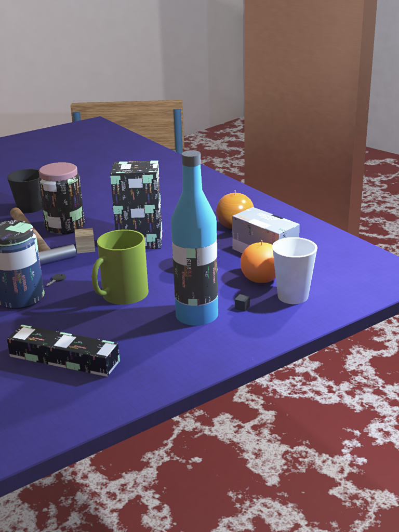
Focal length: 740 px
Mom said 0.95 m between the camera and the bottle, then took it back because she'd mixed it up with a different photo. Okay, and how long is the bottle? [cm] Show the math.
Depth ≈ 123.5 cm
Opposite edges: (190, 150), (198, 324)
Size in pixels = √((198 - 190)² + (324 - 150)²) = 174 px
Physical size = depth × size in pixels / focal length = 123.5 × 174 / 740 = 29.0 cm
